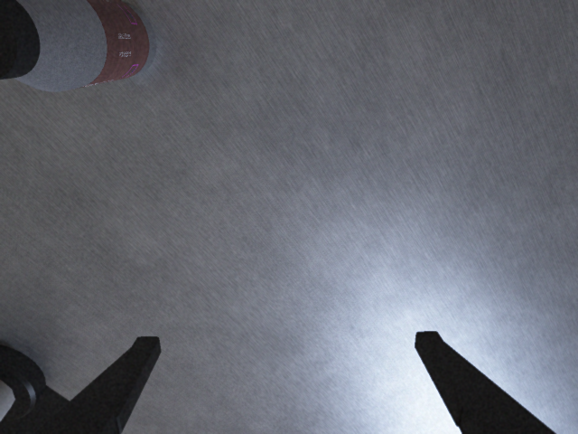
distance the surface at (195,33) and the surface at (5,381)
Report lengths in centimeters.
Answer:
~35.7 cm
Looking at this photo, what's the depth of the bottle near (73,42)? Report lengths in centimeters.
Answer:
~14.6 cm
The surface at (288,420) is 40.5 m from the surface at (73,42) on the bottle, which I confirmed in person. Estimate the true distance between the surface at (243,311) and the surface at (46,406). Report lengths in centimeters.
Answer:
~180.4 cm
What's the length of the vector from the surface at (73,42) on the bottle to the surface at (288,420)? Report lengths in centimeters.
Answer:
40.5 m can't be right. It looks like about 40.5 cm.
